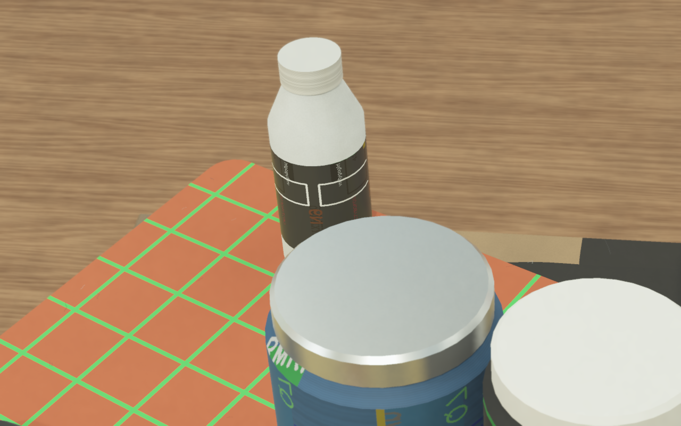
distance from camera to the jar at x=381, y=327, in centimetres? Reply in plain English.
About 54.8 centimeters.
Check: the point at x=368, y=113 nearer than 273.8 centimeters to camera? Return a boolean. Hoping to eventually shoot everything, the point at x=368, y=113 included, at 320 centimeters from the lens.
true
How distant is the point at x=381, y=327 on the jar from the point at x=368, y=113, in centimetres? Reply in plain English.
173 centimeters
